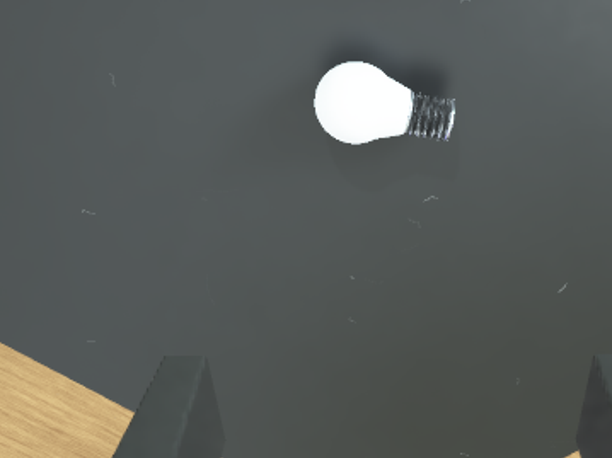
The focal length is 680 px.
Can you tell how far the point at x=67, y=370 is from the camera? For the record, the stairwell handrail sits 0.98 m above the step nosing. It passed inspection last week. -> Around 0.38 m.
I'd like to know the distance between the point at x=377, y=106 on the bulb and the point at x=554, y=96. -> Around 0.08 m.
